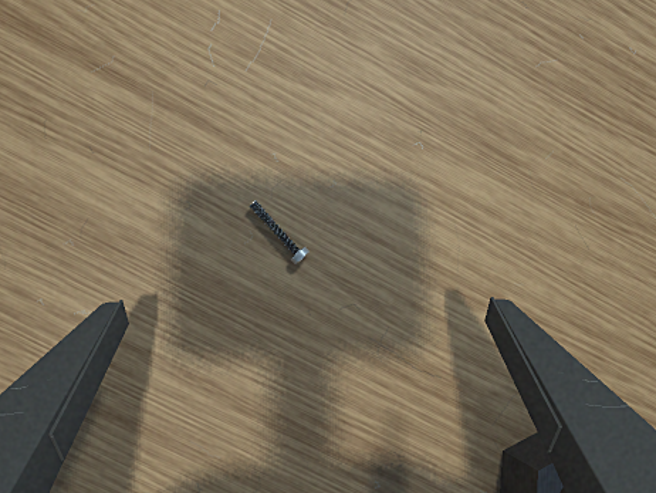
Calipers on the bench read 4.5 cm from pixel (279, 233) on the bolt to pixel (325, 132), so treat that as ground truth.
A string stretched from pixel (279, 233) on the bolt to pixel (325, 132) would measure 4.5 cm.
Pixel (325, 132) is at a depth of 17.8 cm.
